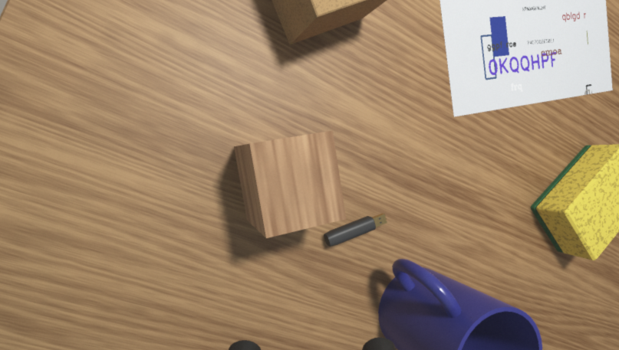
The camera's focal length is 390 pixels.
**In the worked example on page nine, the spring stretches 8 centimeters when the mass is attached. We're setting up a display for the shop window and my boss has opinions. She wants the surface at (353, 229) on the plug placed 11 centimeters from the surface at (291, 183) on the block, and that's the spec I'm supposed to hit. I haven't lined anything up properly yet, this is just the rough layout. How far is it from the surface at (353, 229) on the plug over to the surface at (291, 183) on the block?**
10 centimeters

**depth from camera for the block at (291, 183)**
23 centimeters

